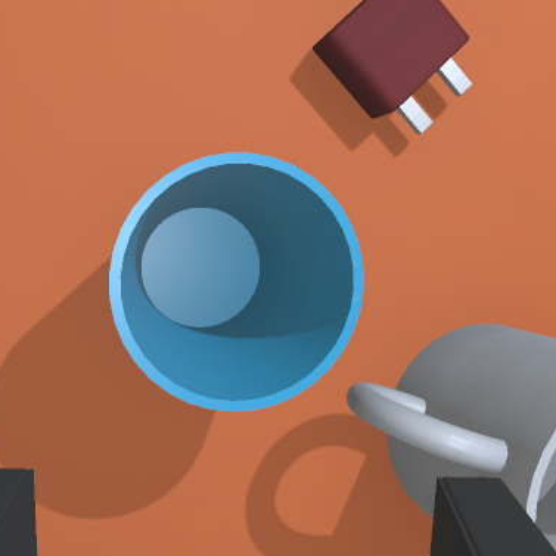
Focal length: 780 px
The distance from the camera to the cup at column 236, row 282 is 288 mm.
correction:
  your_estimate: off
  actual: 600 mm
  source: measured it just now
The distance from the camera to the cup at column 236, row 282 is 600 mm.
